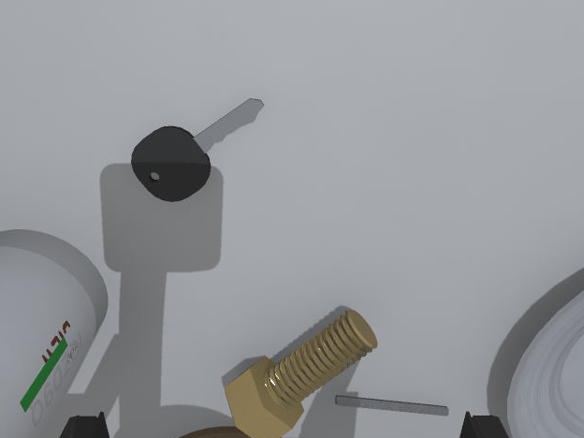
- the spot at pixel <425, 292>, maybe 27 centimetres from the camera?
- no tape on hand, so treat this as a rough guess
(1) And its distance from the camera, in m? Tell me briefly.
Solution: About 0.203 m from the camera.
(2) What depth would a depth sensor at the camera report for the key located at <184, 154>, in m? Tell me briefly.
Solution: The key located at <184, 154> sits about 0.17 m away.
